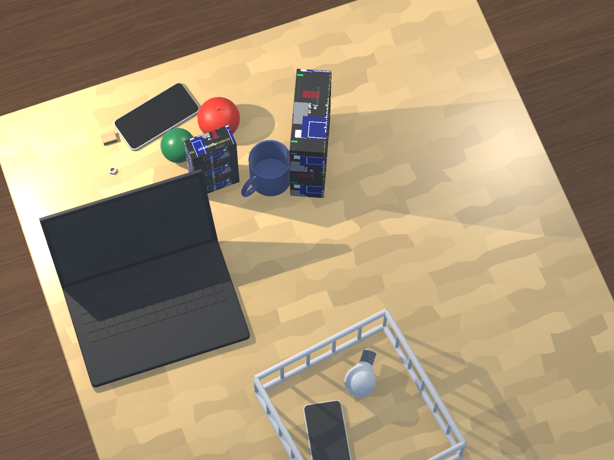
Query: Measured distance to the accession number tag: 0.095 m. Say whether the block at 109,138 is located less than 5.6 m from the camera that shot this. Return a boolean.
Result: True
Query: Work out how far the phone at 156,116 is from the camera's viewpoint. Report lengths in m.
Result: 3.53 m.
